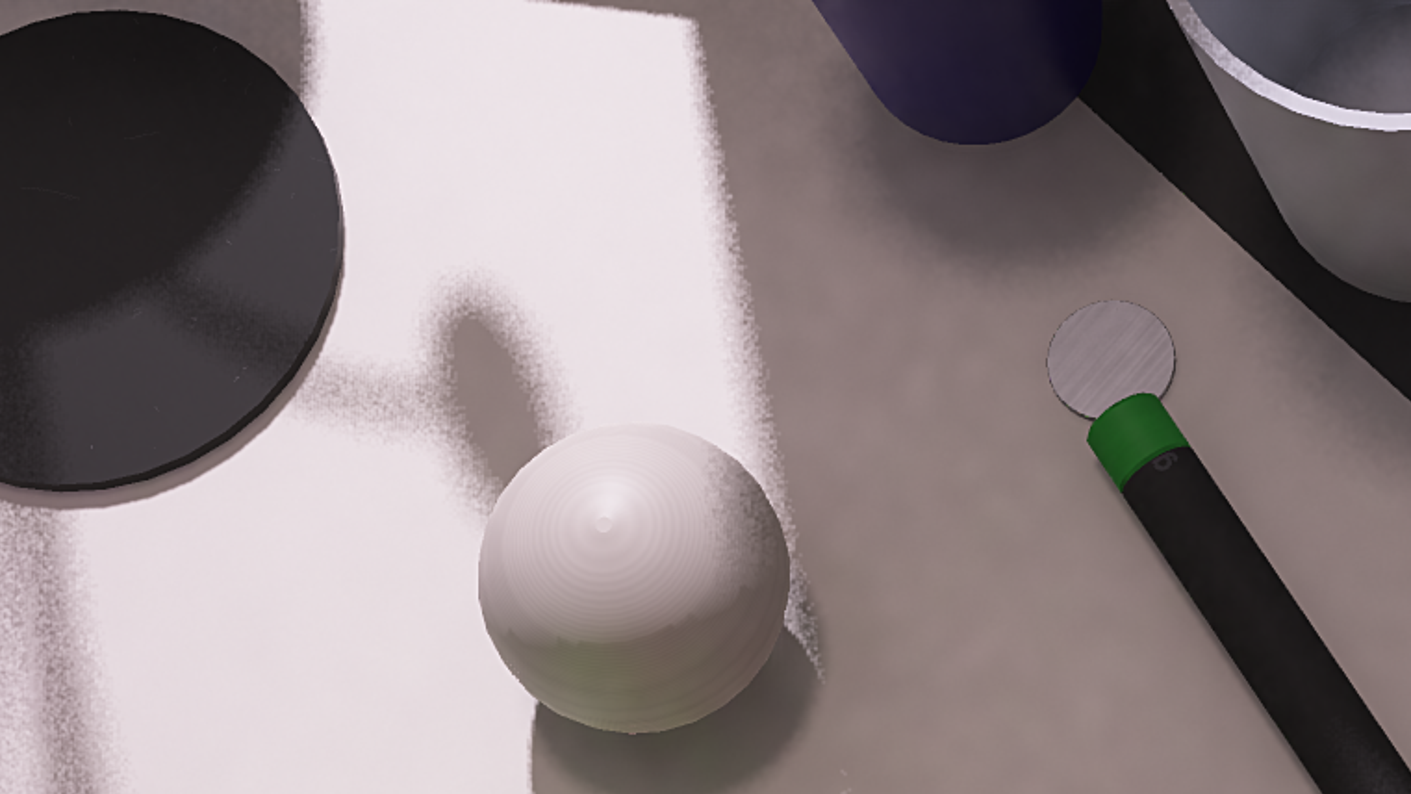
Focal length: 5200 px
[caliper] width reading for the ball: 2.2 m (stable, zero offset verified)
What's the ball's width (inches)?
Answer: That 2.2 m doesn't fit this picture. I'd estimate 2.2 in.
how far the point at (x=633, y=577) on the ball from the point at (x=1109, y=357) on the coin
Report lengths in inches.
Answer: roughly 4.4 in
